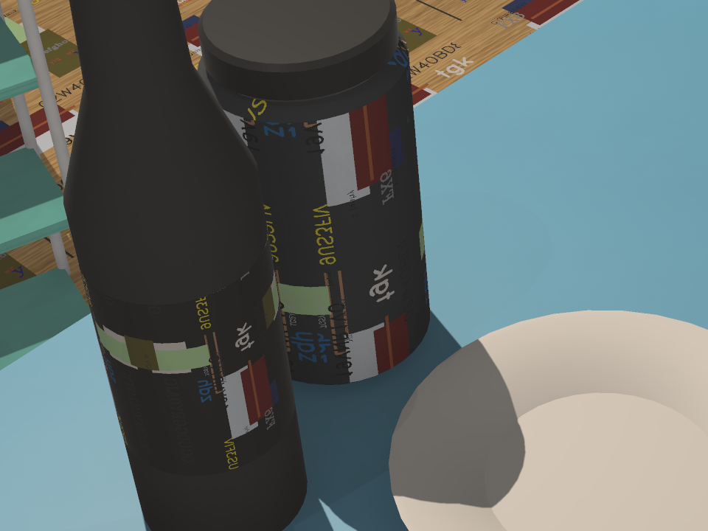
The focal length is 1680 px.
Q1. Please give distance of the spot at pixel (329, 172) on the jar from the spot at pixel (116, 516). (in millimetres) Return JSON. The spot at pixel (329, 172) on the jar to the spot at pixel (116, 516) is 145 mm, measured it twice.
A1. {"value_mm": 145}

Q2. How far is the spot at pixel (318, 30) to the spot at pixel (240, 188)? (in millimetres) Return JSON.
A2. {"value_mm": 83}

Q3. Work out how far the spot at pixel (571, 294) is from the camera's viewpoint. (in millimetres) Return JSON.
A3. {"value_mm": 664}

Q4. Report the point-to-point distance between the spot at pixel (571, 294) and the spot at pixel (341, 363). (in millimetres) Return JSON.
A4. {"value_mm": 103}

